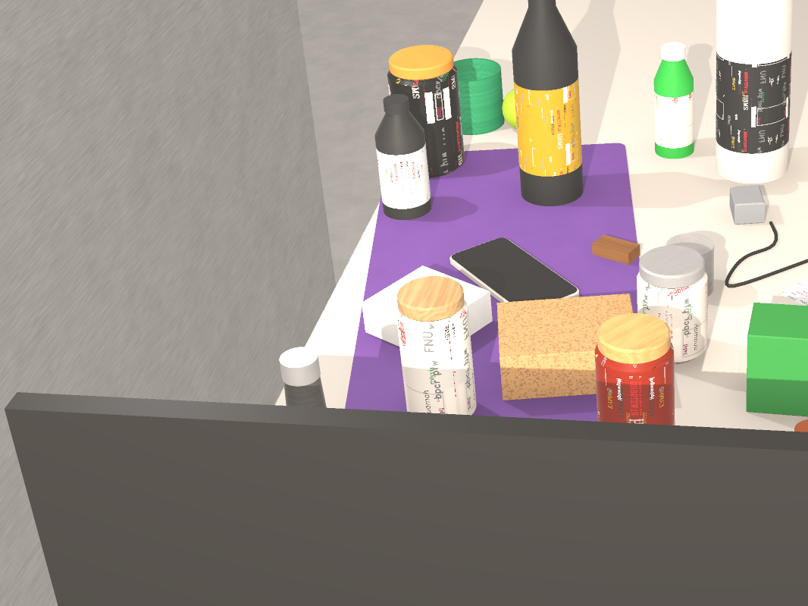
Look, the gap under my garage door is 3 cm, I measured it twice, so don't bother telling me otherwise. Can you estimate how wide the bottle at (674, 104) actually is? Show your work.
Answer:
Depth ~ 197.9 cm
Opposite edges: (654, 100), (692, 100)
Size in pixels = 692 - 654 = 38 px
Focal length ~ 1600 px
True size = depth * size in pixels / focal length = 197.9 * 38 / 1600 = 4.7 cm
